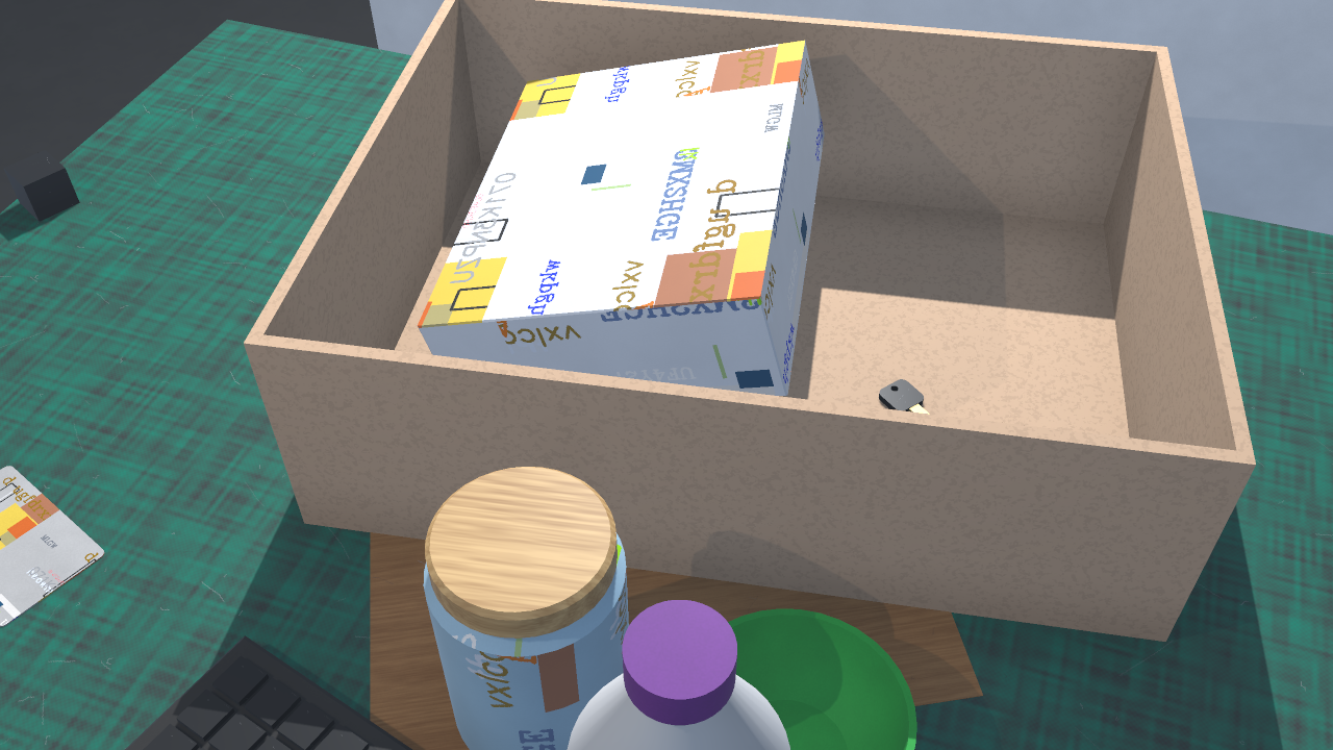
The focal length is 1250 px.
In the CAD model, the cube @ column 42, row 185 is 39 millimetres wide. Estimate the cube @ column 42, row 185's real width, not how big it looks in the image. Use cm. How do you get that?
Physical size = 3.9 cm (given)
Answer: 3.9 cm
